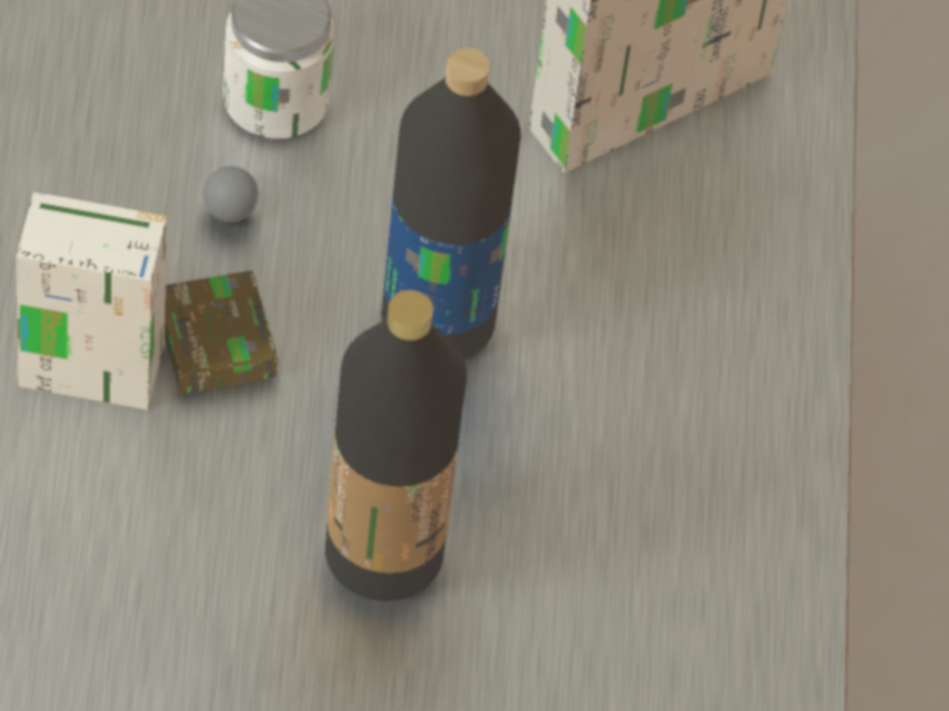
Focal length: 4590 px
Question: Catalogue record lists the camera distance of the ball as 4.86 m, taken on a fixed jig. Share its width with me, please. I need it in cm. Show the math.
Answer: Distance from the camera = 486.0 cm (given)
Edge pixels: (203, 193), (258, 193)
Apparent size = 258 - 203 = 55 px
Actual size = distance from the camera * apparent size / focal length = 486.0 * 55 / 4590 = 5.8 cm
